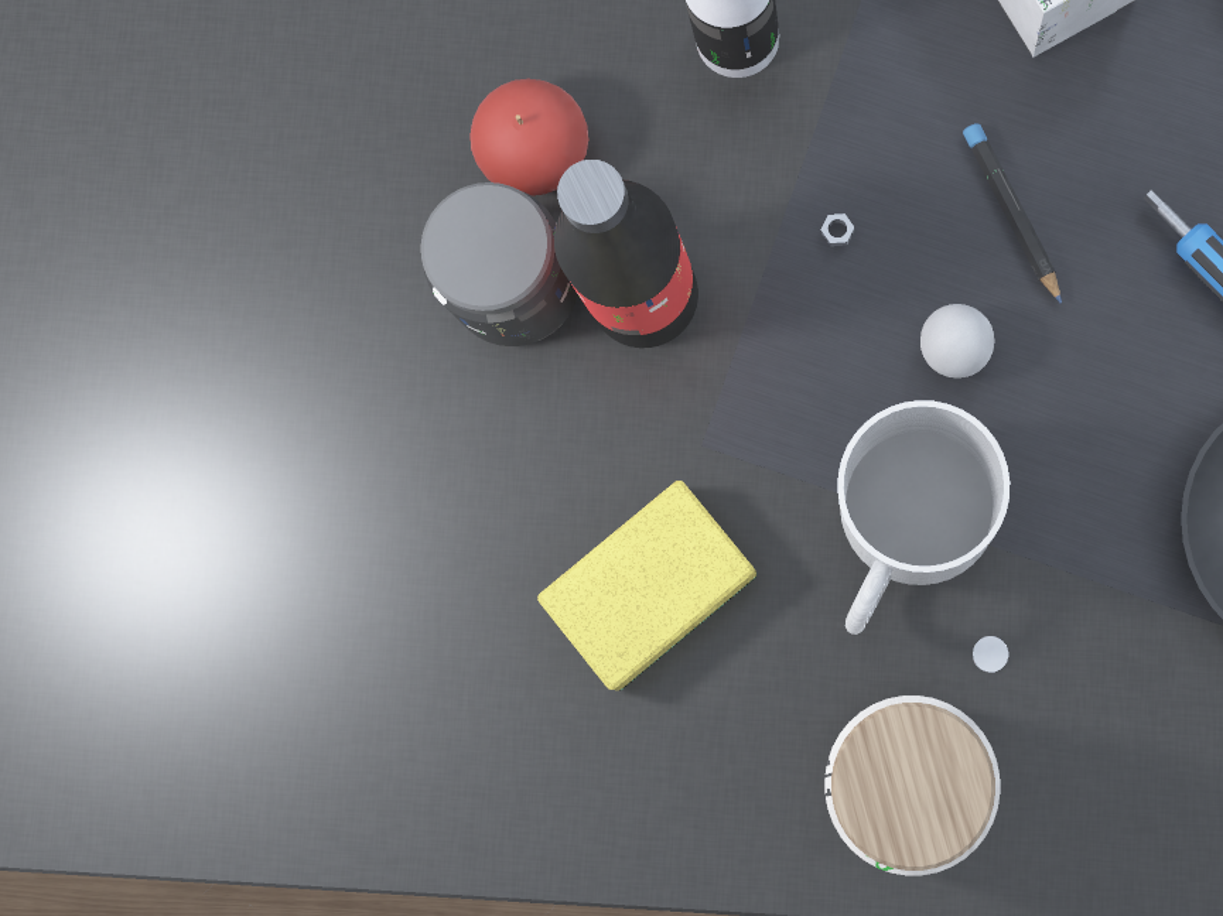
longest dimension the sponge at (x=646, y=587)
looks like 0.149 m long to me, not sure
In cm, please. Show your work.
Depth ~ 110.4 cm
Edges: (574, 647), (718, 527)
Apparent size = sqrt((718 - 574)**2 + (647 - 527)**2) = 187 px
Focal length ~ 2120 px
Real size = depth * apparent size / focal length = 110.4 * 187 / 2120 = 9.7 cm
